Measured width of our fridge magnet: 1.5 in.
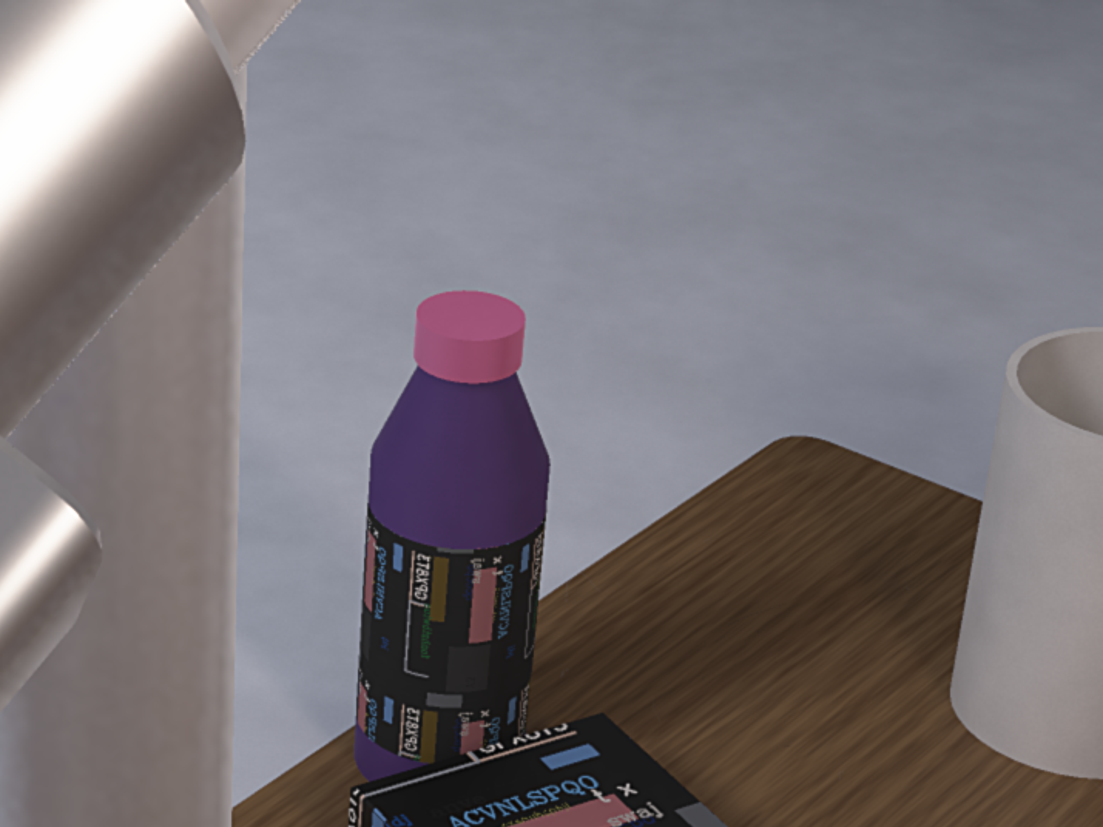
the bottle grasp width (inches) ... 2
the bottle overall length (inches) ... 5
